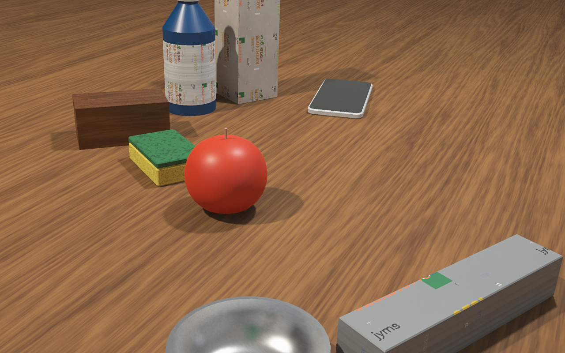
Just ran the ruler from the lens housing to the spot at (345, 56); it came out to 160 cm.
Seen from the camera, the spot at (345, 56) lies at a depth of 160 cm.
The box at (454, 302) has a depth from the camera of 59 cm.
